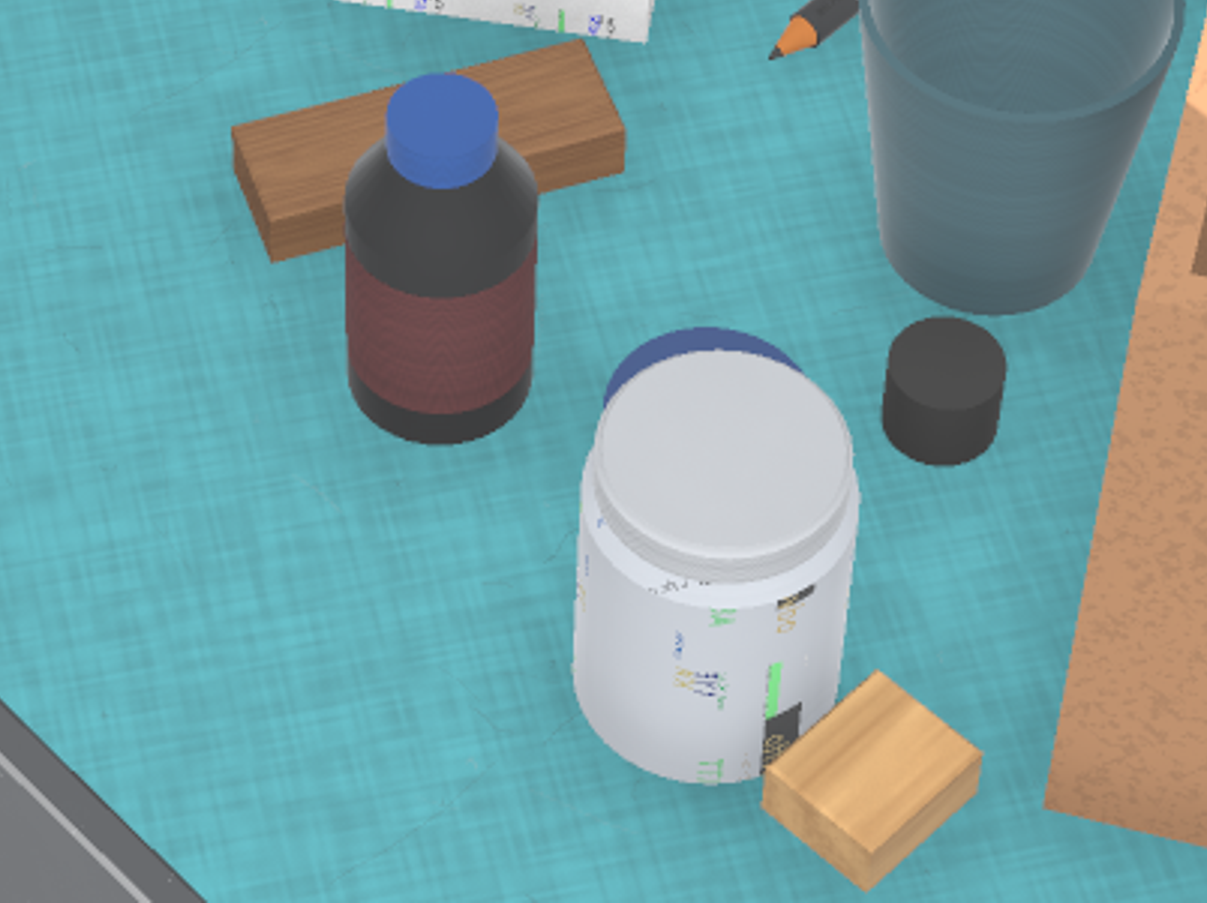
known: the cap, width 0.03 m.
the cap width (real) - 0.03 m
